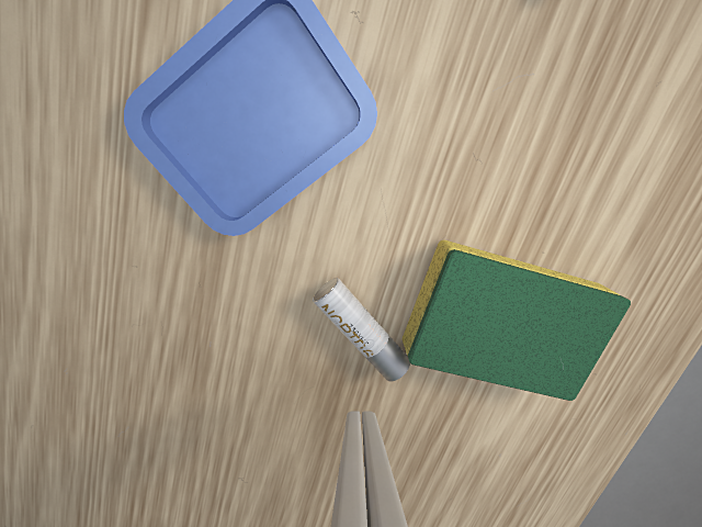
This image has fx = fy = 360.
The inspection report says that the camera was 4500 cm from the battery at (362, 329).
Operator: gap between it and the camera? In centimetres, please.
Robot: I think there's been a mix-up: it looks like 18.9 cm, not 4500 cm.
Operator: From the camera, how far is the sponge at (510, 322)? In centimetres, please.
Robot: About 18.3 cm.
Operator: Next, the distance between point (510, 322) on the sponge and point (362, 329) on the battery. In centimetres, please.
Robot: About 7.6 cm.
